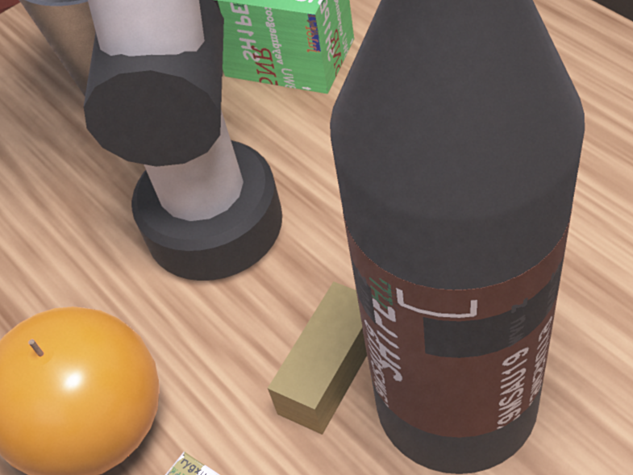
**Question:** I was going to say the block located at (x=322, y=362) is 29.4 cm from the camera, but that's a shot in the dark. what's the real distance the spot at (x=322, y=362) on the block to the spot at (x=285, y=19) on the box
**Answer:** Roughly 20.9 cm in a straight line.

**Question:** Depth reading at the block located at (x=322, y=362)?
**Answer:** Estimated at 40.1 cm.

